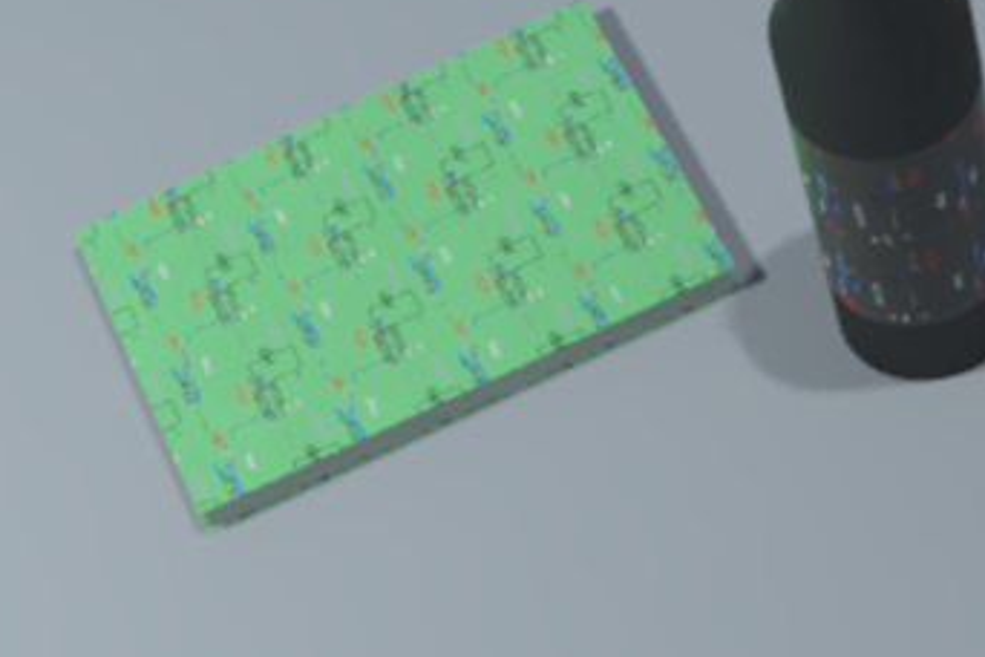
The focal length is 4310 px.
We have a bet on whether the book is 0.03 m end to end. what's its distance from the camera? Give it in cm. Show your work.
Actual size ≈ 23.9 cm
Endpoints: (141, 382), (662, 141)
Size in pixels = √((662 - 141)² + (382 - 141)²) = 574 px
Distance from the camera = focal length · actual size / size in pixels = 4310 · 23.9 / 574 = 179.5 cm
